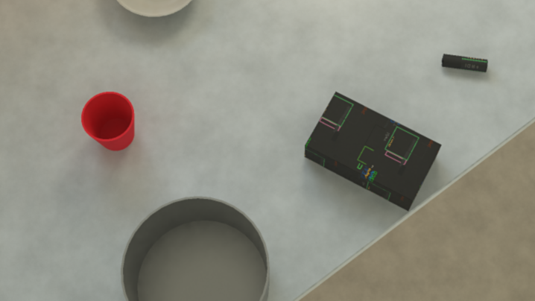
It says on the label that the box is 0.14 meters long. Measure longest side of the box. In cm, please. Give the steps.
Physical size ≈ 14.0 cm (given)
There's nothing to calculate: the length is 14.0 cm.
